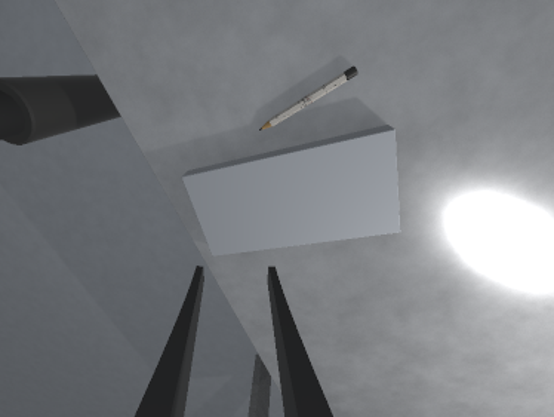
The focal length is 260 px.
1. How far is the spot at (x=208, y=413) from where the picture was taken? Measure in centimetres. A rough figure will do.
195
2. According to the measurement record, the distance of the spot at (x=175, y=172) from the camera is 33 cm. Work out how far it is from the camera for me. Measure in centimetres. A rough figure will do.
33
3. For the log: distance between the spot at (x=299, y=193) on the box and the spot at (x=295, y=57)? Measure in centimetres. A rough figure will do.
14
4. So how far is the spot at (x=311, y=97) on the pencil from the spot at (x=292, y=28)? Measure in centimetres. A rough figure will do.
7
